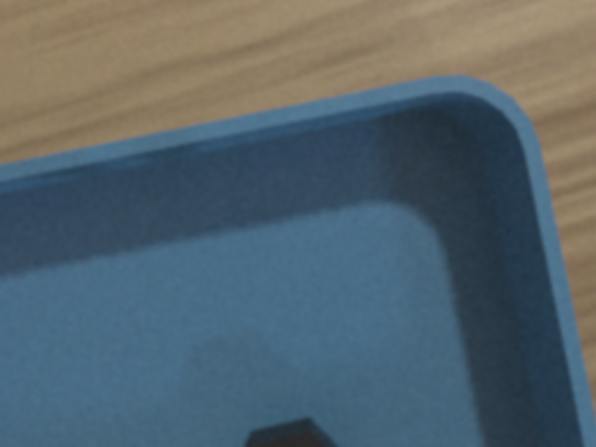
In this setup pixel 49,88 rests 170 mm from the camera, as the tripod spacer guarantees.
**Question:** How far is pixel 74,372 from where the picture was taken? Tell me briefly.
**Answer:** 169 mm.

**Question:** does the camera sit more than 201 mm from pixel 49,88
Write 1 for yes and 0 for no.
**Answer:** 0

